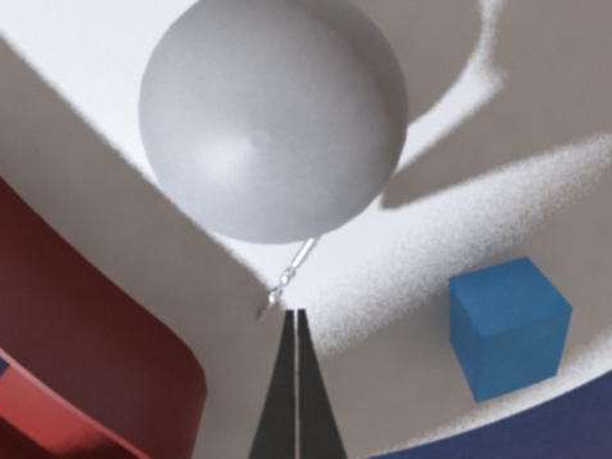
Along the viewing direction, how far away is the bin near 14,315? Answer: About 10.3cm.
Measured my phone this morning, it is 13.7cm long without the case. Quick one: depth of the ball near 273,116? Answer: It's roughly 6.1cm from the lens.
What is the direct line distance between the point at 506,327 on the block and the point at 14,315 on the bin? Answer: My estimate is 17.2cm.
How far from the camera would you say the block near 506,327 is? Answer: About 12cm.
